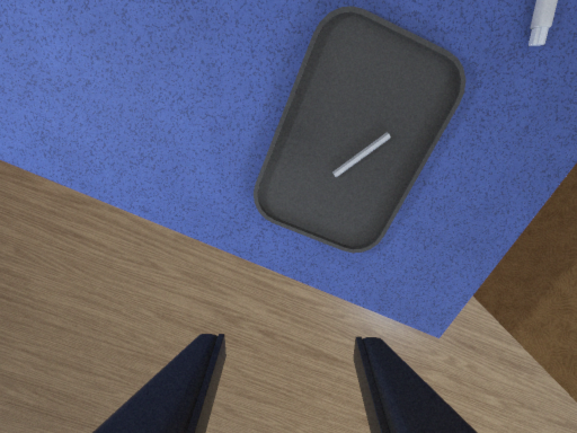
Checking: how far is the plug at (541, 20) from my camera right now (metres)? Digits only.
0.29
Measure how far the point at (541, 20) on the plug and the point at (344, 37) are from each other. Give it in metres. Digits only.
0.191
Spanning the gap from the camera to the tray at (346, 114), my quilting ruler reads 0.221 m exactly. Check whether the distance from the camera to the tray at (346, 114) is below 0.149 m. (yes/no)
No.
